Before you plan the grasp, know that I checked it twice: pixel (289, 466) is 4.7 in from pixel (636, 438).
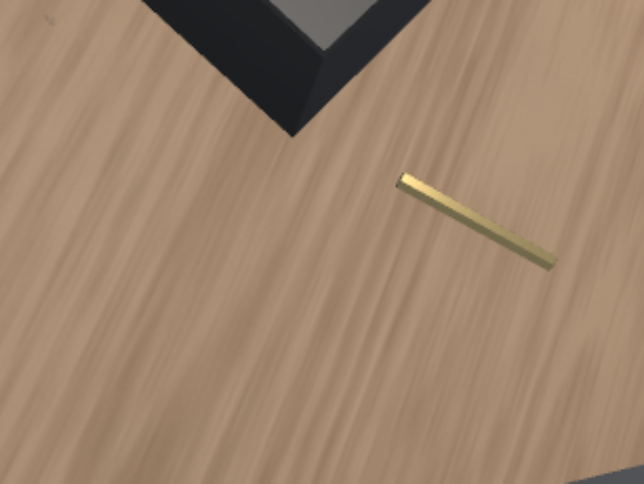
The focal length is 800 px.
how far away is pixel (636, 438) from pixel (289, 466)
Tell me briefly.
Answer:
Straight-line distance, pixel (289, 466) to pixel (636, 438): 4.7 in.
